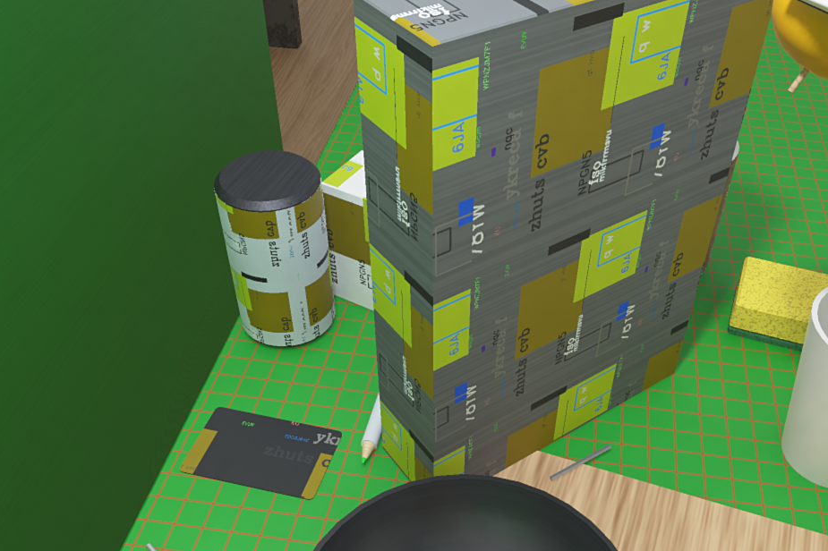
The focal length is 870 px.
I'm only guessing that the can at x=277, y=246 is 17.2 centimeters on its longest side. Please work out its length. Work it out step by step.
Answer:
Distance ≈ 57.4 cm
Endpoints: (261, 151), (300, 344)
Span in the image = sqrt((300 - 261)^2 + (344 - 151)^2) = 197 px
True span = distance * span in the image / focal length = 57.4 * 197 / 870 = 13.0 cm
